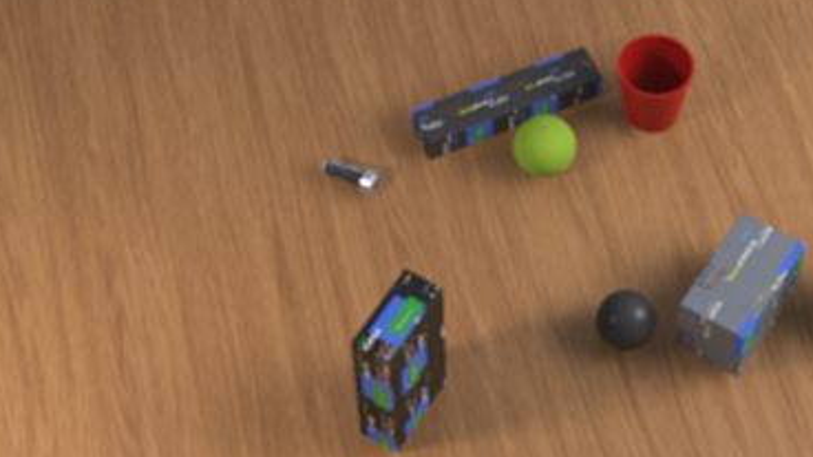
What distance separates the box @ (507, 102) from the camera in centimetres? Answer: Around 232 centimeters.
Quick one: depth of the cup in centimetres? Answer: Roughly 236 centimeters from the viewpoint.
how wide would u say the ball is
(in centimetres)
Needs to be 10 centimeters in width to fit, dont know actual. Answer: roughly 5 centimeters
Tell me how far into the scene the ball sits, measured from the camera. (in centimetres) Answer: 215 centimeters, roughly.
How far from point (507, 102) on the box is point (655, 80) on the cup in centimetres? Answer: approx 15 centimeters
